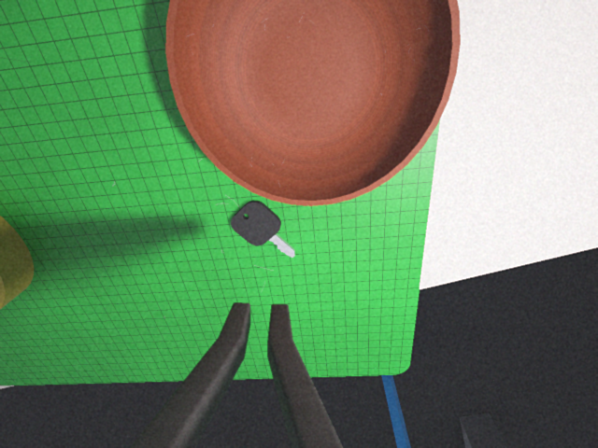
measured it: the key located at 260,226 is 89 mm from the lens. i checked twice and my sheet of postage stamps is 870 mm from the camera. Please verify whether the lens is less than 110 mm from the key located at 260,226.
yep
